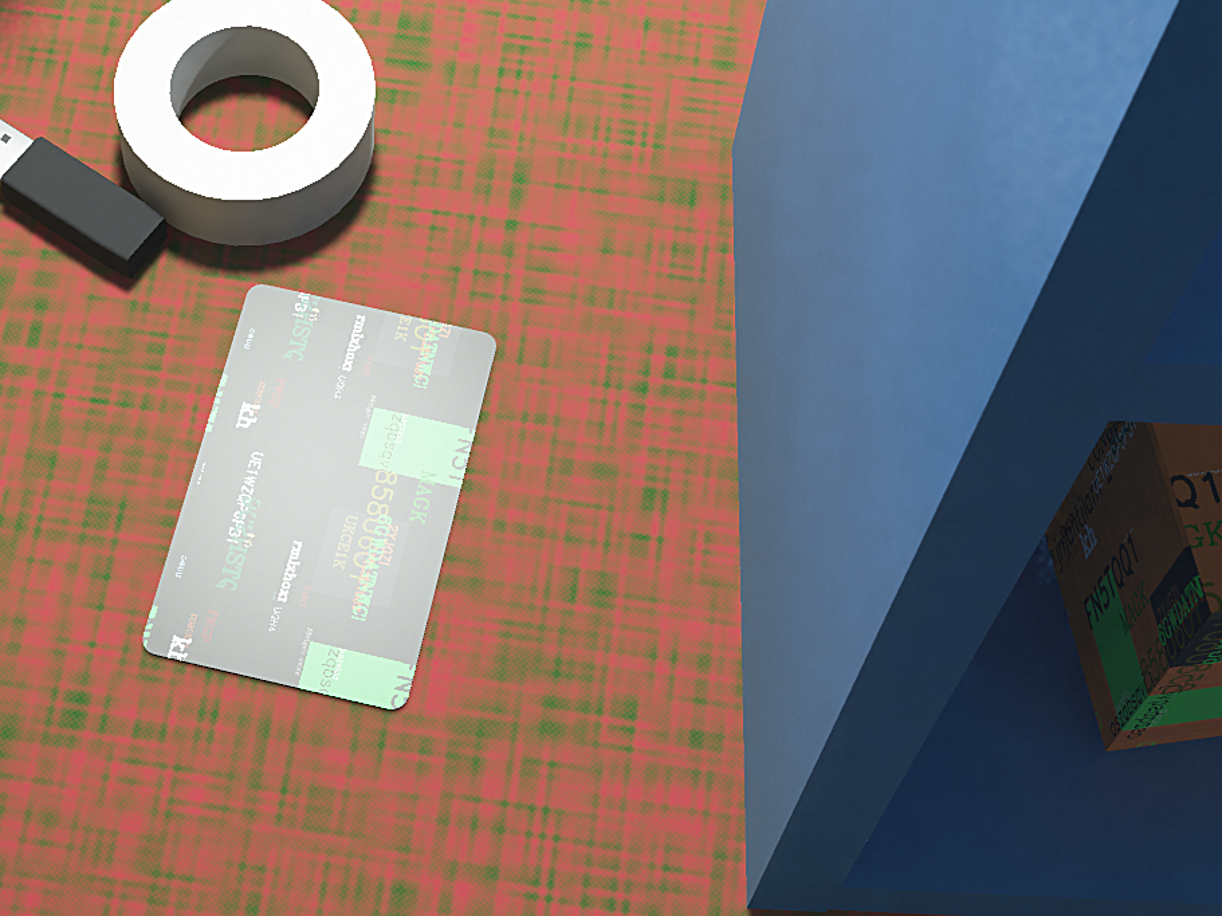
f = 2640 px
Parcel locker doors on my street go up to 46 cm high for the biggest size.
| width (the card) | 5 cm |
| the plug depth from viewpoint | 56 cm |
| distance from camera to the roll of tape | 57 cm |
